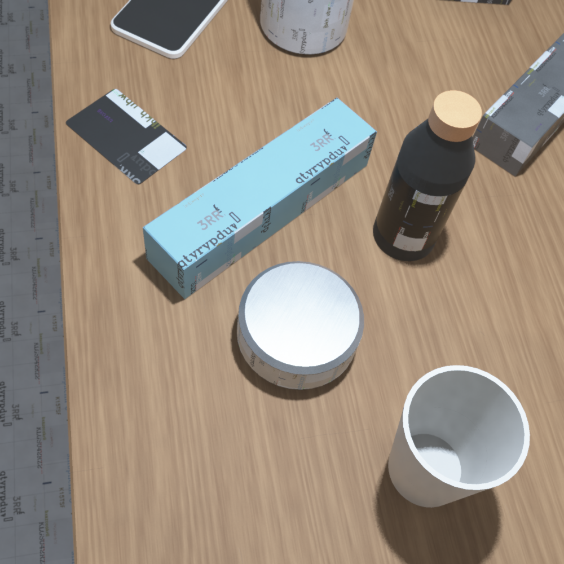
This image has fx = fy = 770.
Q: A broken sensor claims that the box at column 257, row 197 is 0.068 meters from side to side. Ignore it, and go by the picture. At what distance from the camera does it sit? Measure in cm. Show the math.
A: Real size ≈ 5.8 cm
Edges: (238, 163), (284, 225)
Apparent size = √((284 − 238)² + (225 − 163)²) = 77 px
Distance = focal length × real size ÷ apparent size = 770 × 5.8 ÷ 77 = 58.0 cm
